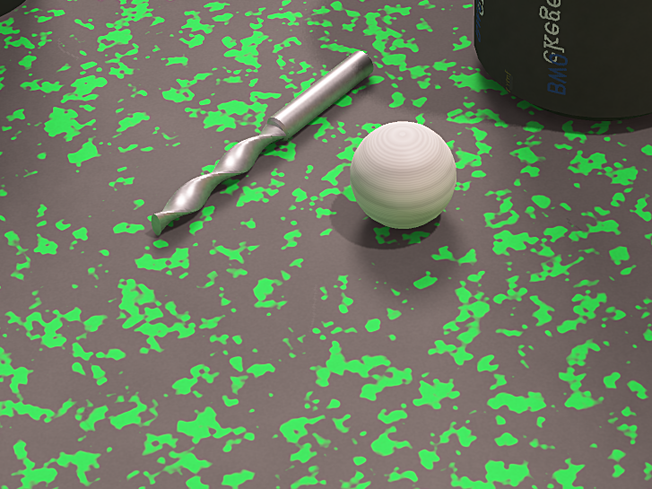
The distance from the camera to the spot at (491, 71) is 46.1 cm.
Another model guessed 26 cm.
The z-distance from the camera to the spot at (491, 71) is 46.1 cm.
